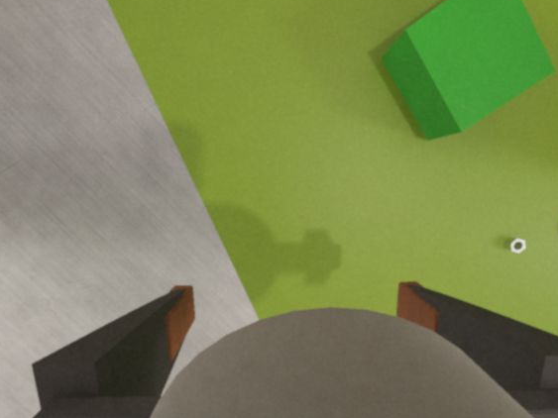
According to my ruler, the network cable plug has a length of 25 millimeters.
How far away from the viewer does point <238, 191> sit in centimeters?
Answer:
19.2
